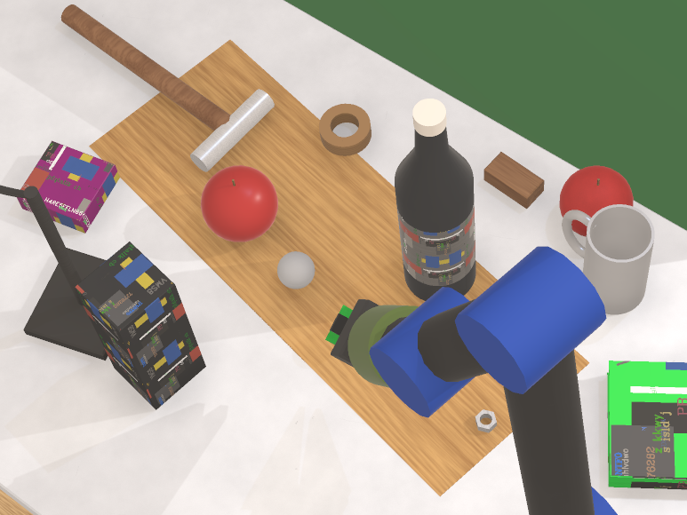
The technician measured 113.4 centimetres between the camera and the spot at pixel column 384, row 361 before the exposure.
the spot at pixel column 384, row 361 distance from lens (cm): 113.4
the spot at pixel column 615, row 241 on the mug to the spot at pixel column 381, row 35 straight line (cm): 79.4
